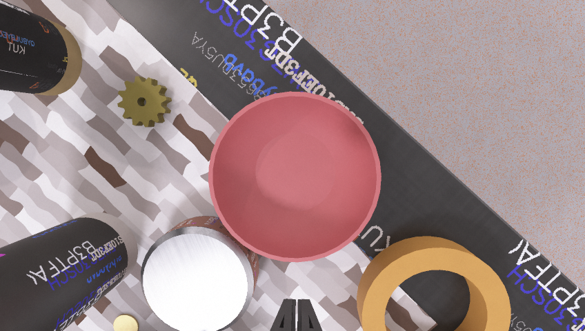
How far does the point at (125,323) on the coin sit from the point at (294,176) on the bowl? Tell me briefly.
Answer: About 20 cm, straight-line.
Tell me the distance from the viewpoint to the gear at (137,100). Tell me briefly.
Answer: Looks like 23 cm.
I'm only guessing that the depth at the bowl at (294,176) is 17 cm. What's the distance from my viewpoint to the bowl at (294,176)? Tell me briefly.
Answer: Depth: 24 cm.
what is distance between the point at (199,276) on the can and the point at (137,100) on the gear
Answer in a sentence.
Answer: I get 14 cm.
